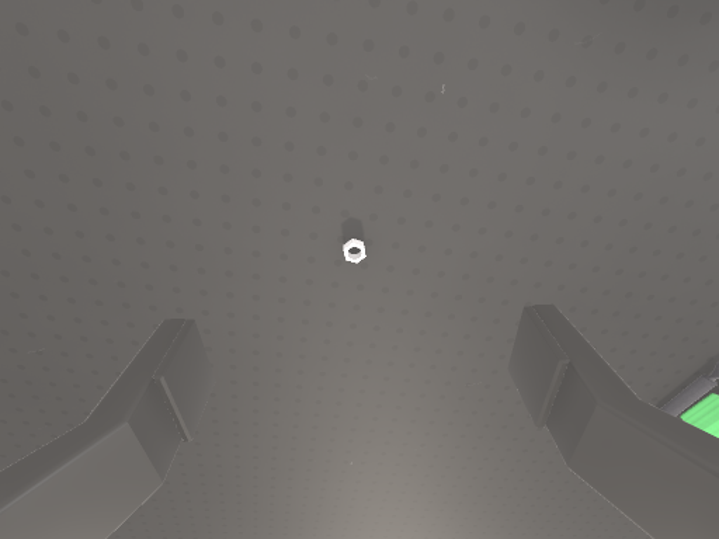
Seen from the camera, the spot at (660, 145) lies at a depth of 0.155m.
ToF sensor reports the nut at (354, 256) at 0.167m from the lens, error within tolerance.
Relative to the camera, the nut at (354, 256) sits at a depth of 0.167m.
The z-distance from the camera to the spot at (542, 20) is 0.123m.
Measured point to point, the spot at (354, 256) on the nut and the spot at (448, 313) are 0.061m apart.
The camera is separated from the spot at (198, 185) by 0.149m.
